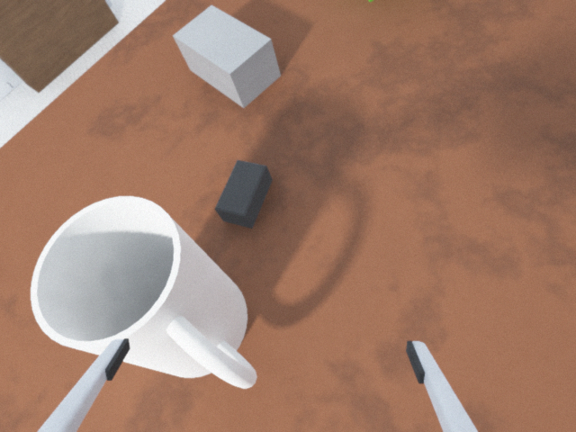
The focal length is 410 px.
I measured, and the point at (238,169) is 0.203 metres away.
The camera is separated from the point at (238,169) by 0.203 metres.
